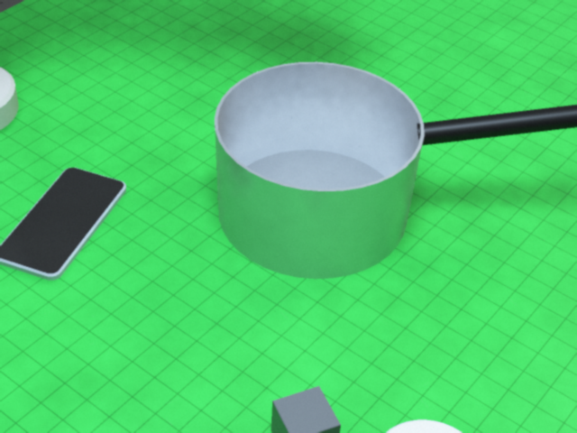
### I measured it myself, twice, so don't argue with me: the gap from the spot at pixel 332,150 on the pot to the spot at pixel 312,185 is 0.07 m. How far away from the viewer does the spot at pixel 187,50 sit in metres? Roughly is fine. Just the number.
1.46

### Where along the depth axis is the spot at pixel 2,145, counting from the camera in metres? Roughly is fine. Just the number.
1.28

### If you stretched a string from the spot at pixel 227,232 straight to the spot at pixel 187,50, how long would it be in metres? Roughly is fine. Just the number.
0.39

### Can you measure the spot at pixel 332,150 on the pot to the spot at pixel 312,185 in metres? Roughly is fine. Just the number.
0.07

